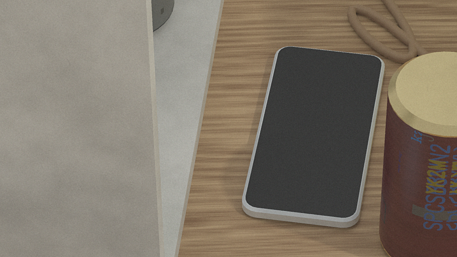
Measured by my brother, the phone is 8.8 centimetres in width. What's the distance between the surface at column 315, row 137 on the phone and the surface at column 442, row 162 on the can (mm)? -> 193
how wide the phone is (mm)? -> 88
